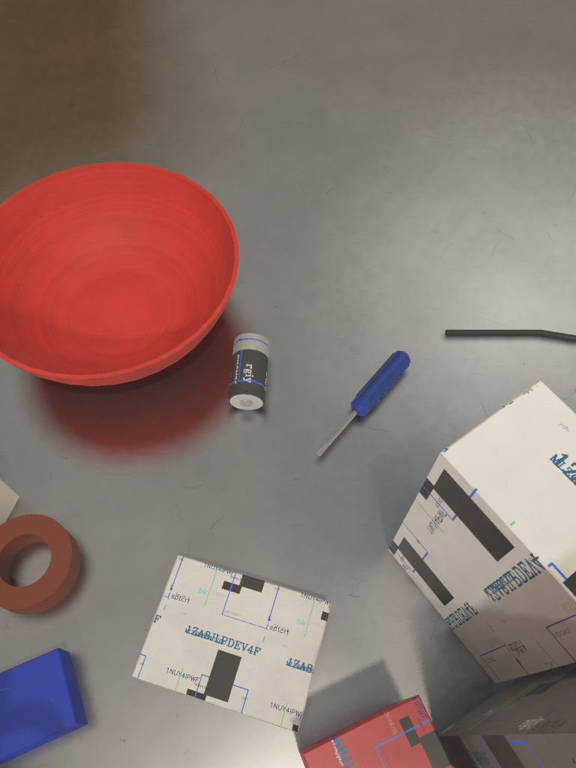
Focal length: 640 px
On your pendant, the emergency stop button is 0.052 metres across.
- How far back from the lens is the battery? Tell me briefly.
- About 0.45 metres.
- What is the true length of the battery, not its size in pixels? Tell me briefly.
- around 0.06 metres
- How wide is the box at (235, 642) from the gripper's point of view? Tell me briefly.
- 0.09 metres or so.
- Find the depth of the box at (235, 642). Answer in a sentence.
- It's 0.36 metres away.
